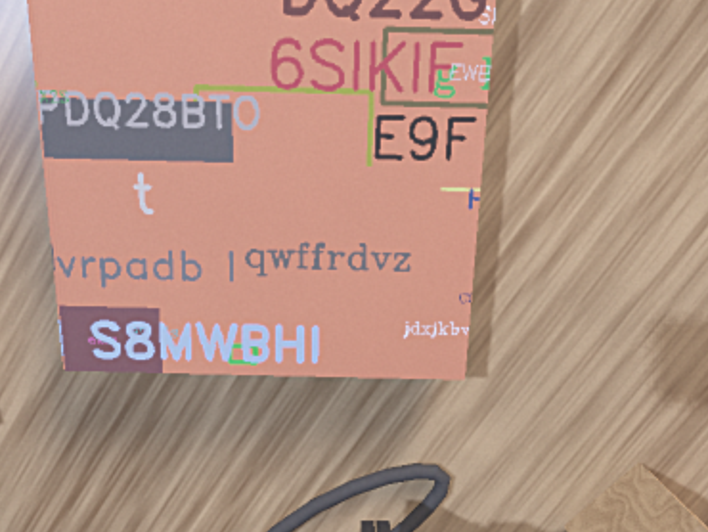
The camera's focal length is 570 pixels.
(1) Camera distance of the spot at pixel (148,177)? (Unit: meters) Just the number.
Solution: 0.156
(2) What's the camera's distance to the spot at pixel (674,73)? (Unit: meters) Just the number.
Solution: 0.171
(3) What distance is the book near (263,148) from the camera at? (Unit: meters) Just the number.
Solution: 0.155
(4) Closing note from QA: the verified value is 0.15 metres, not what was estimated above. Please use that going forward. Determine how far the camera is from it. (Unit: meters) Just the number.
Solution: 0.15
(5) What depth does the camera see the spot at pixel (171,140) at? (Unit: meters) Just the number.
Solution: 0.149
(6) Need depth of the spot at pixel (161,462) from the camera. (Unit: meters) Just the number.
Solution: 0.183
